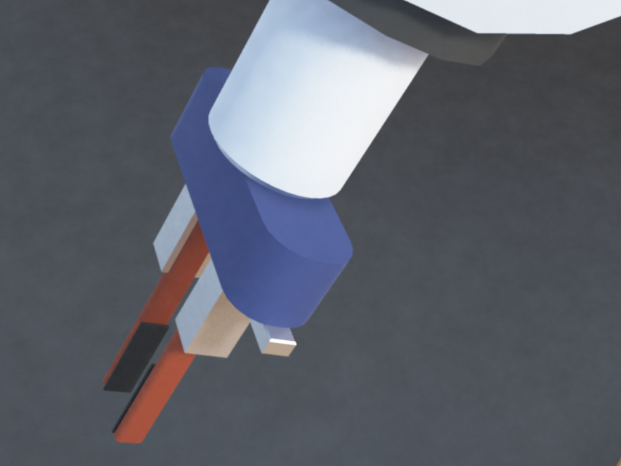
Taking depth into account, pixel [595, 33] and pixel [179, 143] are 219 cm apart.
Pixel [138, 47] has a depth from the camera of 227 cm.
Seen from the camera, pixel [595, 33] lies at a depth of 232 cm.
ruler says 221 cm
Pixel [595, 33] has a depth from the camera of 221 cm.
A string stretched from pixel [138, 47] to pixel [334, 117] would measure 200 cm.
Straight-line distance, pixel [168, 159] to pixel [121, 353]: 159 cm.
